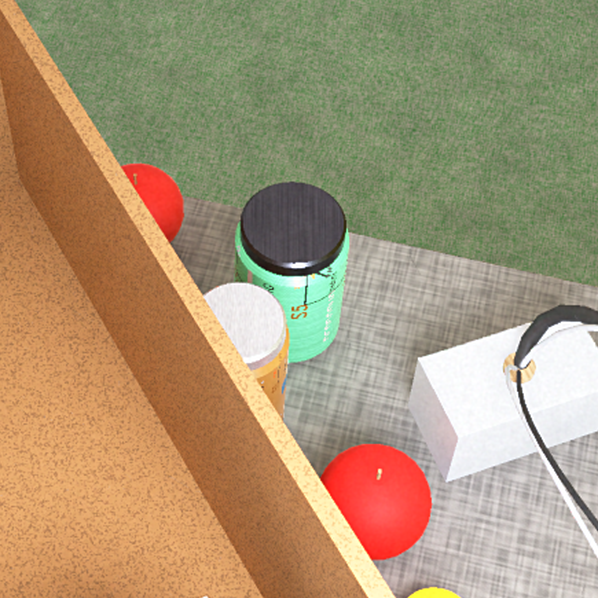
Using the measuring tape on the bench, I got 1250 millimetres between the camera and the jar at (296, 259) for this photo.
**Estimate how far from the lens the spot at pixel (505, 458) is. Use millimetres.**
1328 millimetres.

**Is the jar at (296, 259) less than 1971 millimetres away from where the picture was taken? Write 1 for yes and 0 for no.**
1

